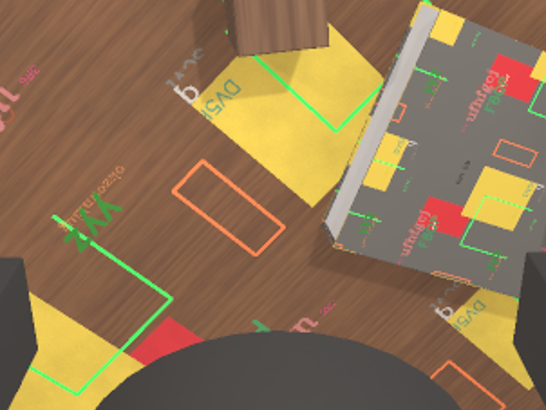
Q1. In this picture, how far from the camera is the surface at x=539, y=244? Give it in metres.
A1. 0.418m.

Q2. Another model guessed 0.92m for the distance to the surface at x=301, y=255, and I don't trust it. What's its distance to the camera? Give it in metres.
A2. 0.427m.

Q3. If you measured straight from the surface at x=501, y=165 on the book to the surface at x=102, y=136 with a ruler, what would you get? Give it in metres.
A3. 0.226m.

